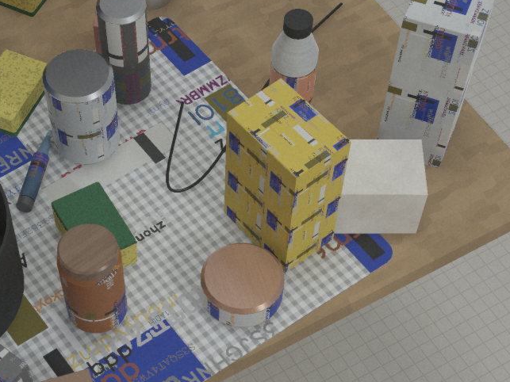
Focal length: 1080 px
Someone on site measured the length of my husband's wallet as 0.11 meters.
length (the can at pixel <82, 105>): 0.12 meters
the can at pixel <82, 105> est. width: 0.07 meters
